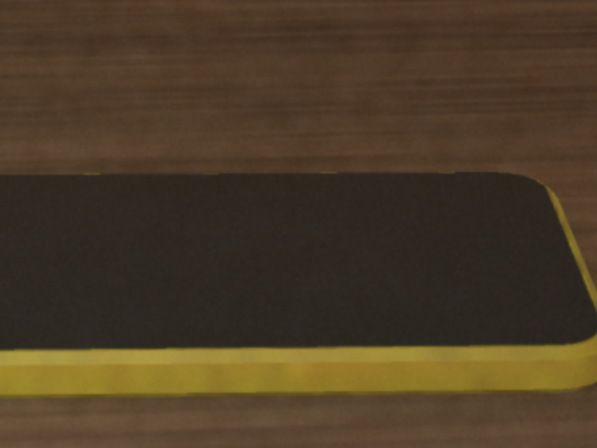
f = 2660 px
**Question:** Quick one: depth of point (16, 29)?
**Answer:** 547 mm

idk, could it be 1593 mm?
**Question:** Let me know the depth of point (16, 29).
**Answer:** 547 mm

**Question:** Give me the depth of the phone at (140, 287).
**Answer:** 419 mm

